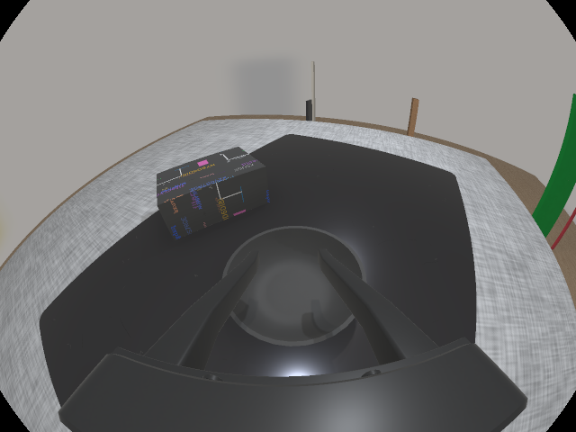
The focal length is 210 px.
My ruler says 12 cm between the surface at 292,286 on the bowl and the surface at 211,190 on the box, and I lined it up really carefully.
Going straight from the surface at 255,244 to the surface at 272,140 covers 32.3 cm.
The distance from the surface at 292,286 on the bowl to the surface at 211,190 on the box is 12 cm.
